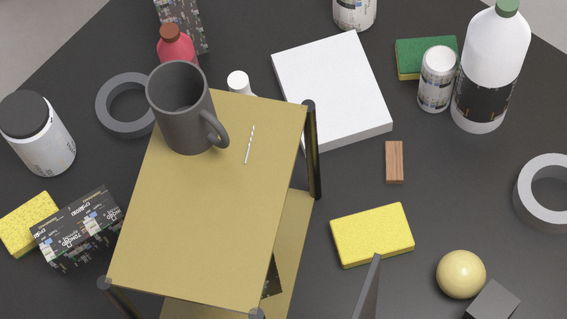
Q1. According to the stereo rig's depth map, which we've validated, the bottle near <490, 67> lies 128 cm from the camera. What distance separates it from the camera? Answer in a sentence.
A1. Along the camera's viewing axis, the bottle near <490, 67> is 128 cm out.

